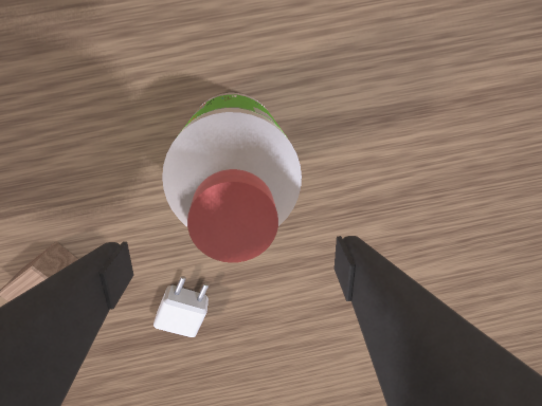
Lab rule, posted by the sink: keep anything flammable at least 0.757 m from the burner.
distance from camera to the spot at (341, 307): 0.302 m.
